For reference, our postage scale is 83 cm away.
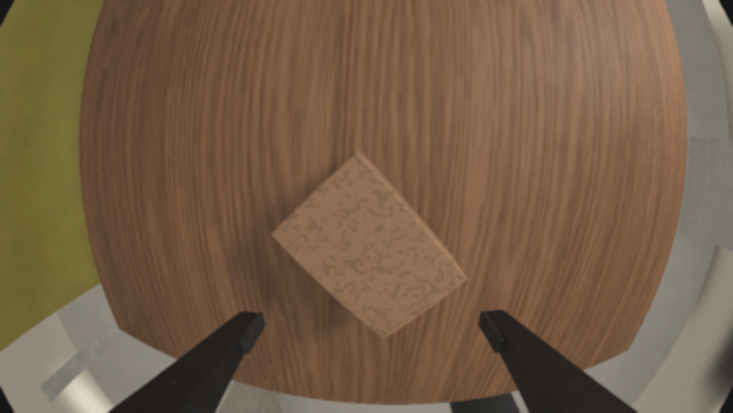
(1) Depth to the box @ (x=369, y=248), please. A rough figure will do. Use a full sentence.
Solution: The distance between the lens and the box @ (x=369, y=248) is 11 cm.
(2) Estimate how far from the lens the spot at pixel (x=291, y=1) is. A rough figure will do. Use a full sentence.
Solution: The spot at pixel (x=291, y=1) has a depth from the camera of 12 cm.
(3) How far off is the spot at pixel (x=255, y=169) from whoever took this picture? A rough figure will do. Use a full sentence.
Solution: The spot at pixel (x=255, y=169) has a depth from the camera of 14 cm.
